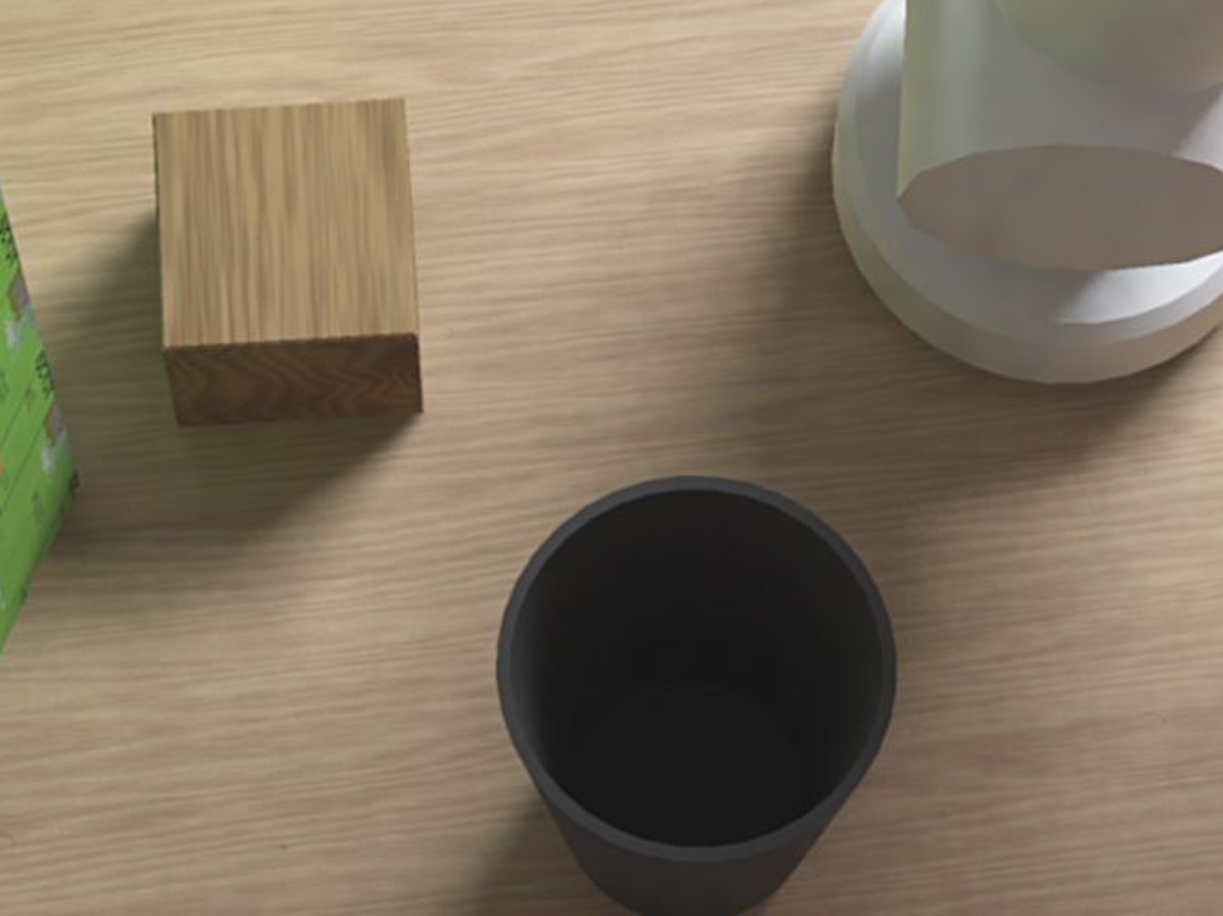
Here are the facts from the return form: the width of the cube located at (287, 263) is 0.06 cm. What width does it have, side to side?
Roughly 0.06 m. The 0.06 cm figure must have the wrong number or unit.
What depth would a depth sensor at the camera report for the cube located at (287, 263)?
1.33 m
